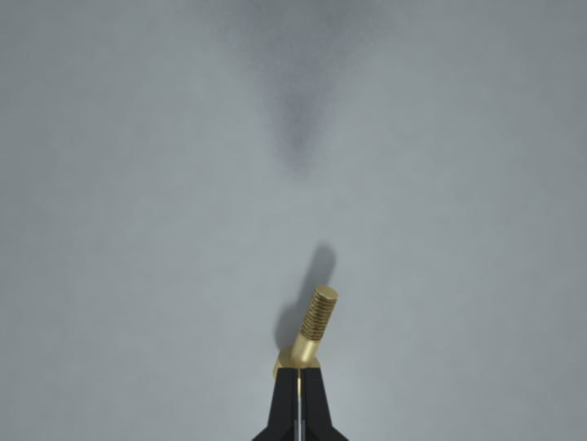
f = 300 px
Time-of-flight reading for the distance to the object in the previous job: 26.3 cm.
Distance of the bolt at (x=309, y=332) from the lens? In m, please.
0.19

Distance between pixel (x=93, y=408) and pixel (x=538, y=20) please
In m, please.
0.398

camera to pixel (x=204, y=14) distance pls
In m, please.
0.168

